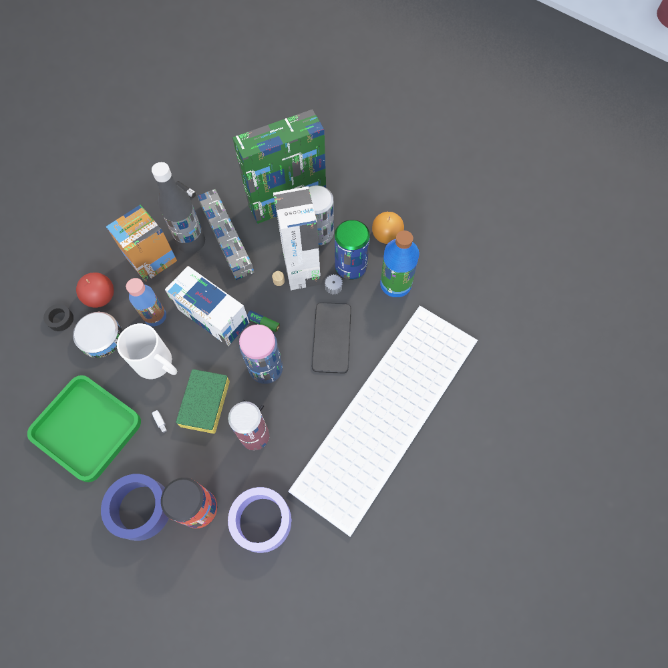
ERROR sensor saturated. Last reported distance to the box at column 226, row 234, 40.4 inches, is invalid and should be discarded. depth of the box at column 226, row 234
About 47.1 inches
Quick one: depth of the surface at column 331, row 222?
About 46.3 inches
